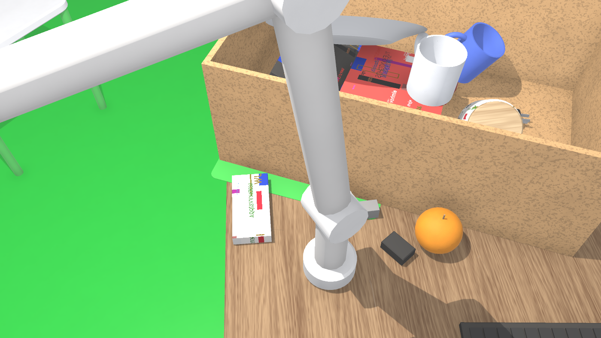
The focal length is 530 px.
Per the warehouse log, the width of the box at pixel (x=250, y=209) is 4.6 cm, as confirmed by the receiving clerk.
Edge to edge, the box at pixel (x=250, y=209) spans 4.6 cm.
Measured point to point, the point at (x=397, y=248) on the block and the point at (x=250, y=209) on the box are 18.3 cm apart.
